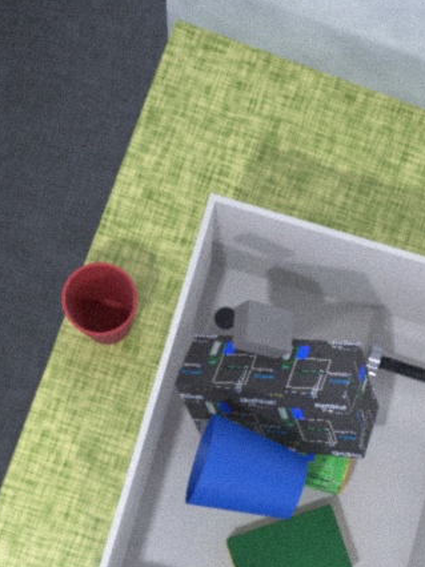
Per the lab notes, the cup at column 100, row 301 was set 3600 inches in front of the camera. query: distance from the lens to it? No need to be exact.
It looks closer to 48 inches, so I'd double-check that 3600 inches.
